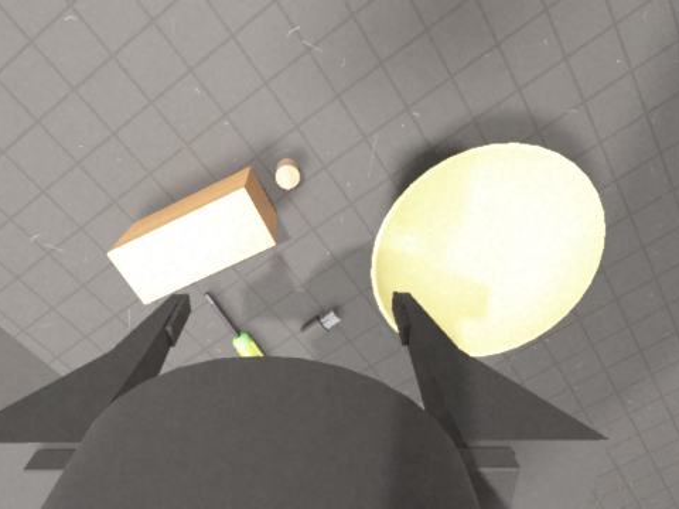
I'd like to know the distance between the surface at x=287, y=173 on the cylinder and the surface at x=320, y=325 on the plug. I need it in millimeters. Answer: Going straight from the surface at x=287, y=173 on the cylinder to the surface at x=320, y=325 on the plug covers 143 millimetres.
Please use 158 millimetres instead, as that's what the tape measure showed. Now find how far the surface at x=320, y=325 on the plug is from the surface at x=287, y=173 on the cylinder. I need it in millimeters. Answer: A string stretched from the surface at x=287, y=173 on the cylinder to the surface at x=320, y=325 on the plug would measure 158 millimetres.
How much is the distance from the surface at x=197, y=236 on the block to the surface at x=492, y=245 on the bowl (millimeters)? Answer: In the real scene, the surface at x=197, y=236 on the block and the surface at x=492, y=245 on the bowl are separated by 271 millimetres, point to point.
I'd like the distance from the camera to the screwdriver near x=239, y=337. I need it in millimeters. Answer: The distance from the camera to the screwdriver near x=239, y=337 is 428 millimetres.
